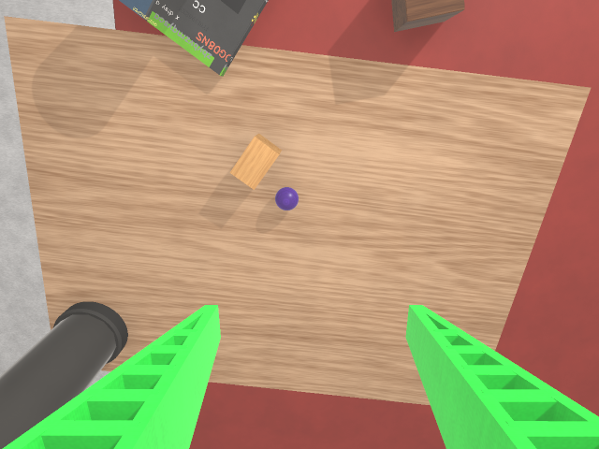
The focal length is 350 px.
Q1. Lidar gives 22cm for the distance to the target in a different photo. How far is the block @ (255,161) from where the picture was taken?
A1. Its depth is about 36.1cm.

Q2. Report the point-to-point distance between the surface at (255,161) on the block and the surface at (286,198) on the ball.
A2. Approximately 5.3cm.

